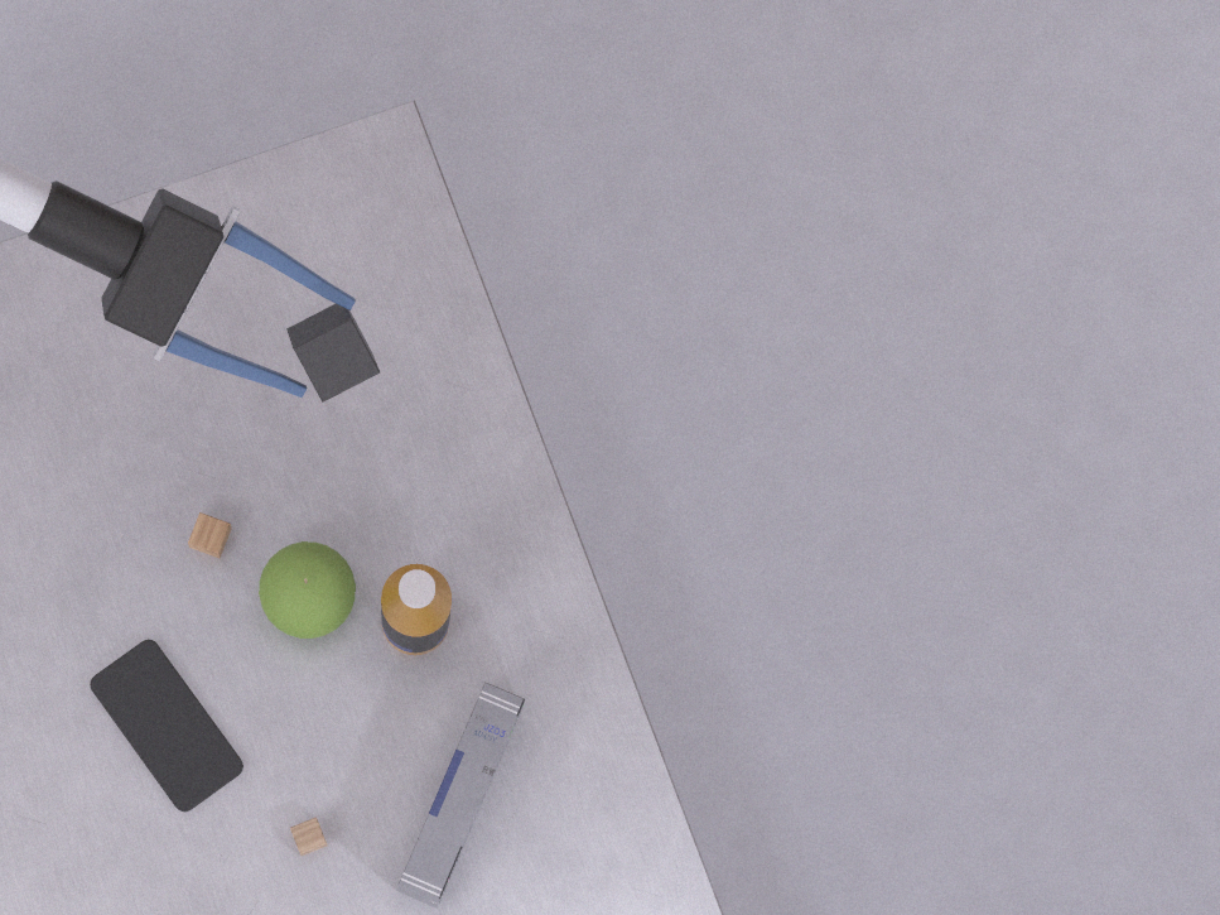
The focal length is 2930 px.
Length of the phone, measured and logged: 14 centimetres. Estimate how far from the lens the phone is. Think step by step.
True size = 14.0 cm (given)
Edge pixels: (119, 659), (214, 792)
Apparent size = sqrt((214 - 119)**2 + (792 - 659)**2) = 163 px
Depth = focal length * true size / apparent size = 2930 * 14.0 / 163 = 251.7 cm
